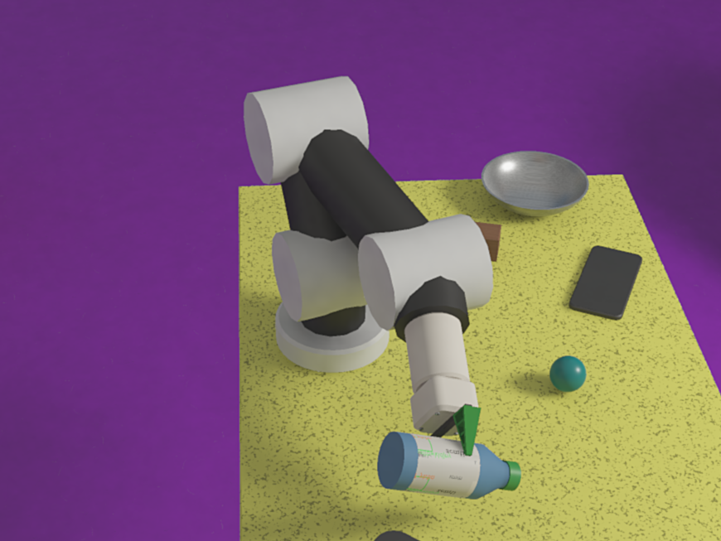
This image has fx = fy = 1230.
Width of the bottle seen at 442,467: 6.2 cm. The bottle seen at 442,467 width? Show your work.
Real span = 6.2 cm (given)
No estimate is needed, so the answer is 6.2 cm.
